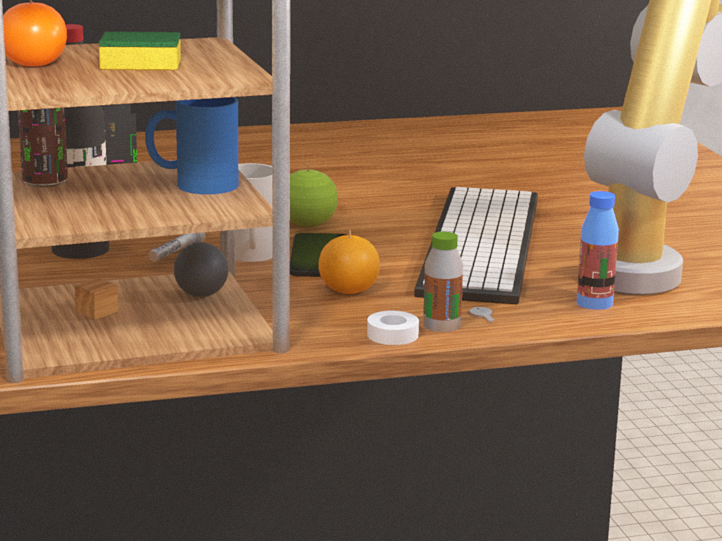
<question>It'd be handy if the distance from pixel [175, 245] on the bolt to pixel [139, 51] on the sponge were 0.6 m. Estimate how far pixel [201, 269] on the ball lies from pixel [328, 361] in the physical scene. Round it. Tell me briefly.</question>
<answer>Around 0.2 m.</answer>
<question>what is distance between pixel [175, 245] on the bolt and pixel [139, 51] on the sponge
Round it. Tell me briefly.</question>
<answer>The distance is about 0.4 m.</answer>
